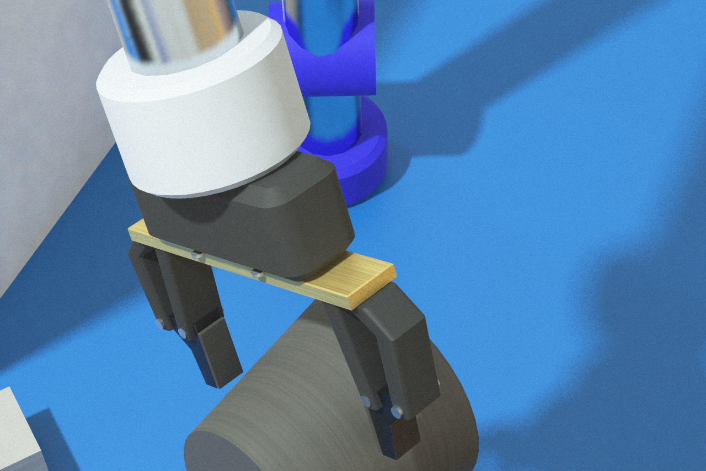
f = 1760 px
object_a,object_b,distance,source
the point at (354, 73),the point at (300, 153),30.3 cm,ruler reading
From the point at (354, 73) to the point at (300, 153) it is 30.3 cm.
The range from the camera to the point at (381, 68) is 94 cm.
